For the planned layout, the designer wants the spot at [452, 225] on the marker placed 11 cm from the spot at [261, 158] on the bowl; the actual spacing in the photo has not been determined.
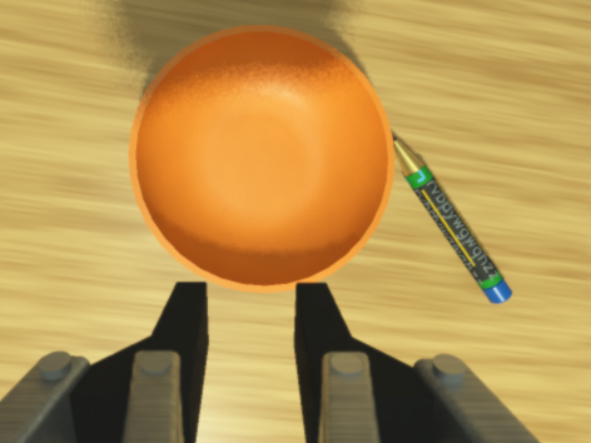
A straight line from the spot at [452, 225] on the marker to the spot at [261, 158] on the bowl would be 9.9 cm long.
